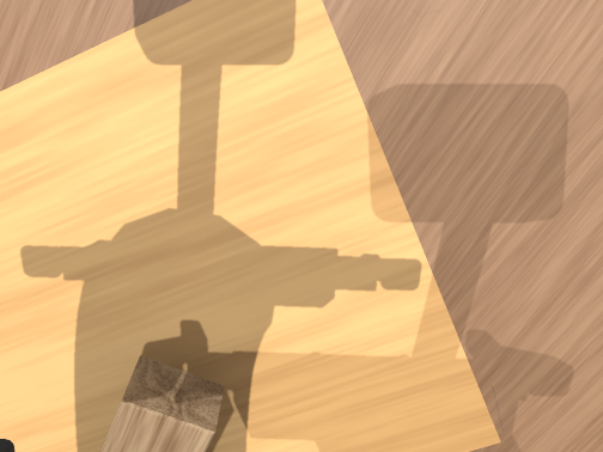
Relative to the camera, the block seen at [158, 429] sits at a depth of 28.5 cm.
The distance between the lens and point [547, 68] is 24.2 cm.
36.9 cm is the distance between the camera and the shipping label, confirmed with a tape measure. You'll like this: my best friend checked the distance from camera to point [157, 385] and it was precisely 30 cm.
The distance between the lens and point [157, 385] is 30 cm.
